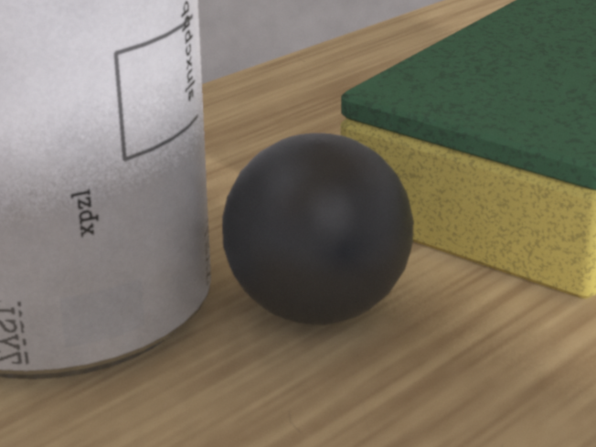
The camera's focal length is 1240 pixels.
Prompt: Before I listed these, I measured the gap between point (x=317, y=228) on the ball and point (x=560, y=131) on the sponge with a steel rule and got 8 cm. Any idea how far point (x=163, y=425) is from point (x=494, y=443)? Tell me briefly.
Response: I get 7.5 cm.

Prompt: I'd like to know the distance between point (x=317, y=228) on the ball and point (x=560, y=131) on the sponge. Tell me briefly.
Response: No need to estimate: it's 8 cm.

